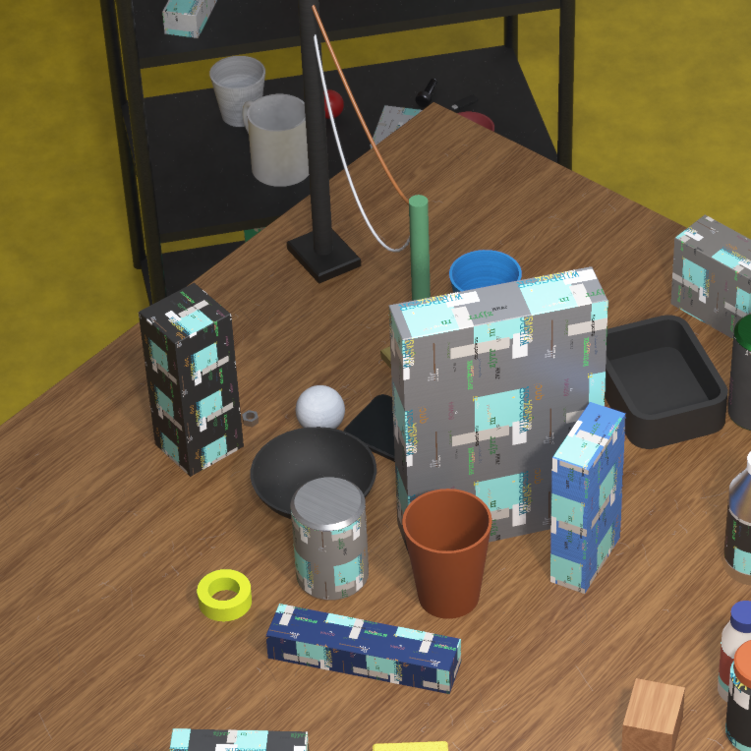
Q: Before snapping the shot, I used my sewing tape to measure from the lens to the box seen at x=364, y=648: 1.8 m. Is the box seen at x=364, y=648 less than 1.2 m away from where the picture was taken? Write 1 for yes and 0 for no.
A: 0
